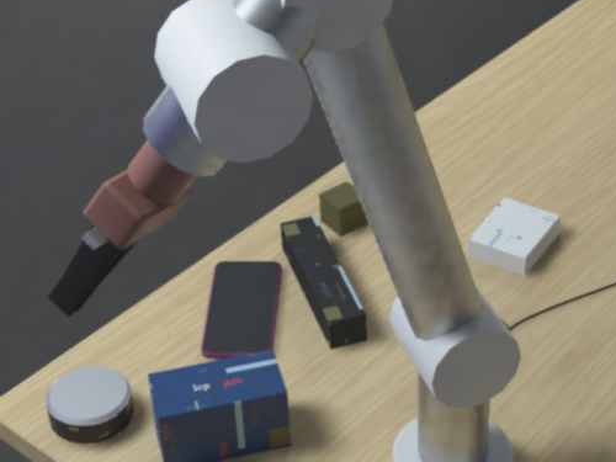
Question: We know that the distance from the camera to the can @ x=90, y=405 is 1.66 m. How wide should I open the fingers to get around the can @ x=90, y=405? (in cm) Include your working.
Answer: Depth ≈ 166.0 cm, as given
Edge pixels: (48, 412), (132, 397)
Size in pixels = sqrt((132 - 48)^2 + (412 - 397)^2) = 85 px
Focal length ≈ 1670 px
Actual size = depth * size in pixels / focal length = 166.0 * 85 / 1670 = 8.4 cm
